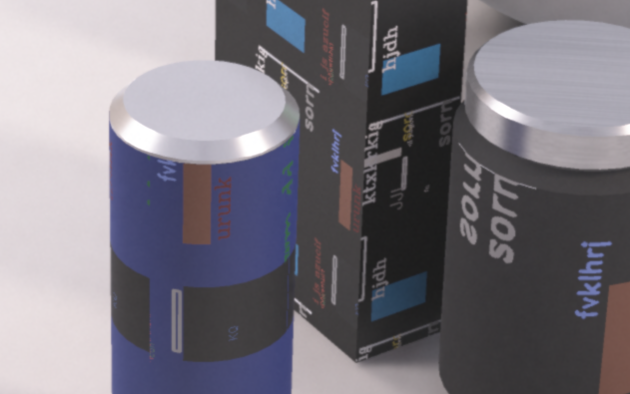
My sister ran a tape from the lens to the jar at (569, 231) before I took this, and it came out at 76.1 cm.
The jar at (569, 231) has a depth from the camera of 76.1 cm.
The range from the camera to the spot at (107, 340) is 84.4 cm.
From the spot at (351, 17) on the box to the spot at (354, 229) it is 6.7 cm.
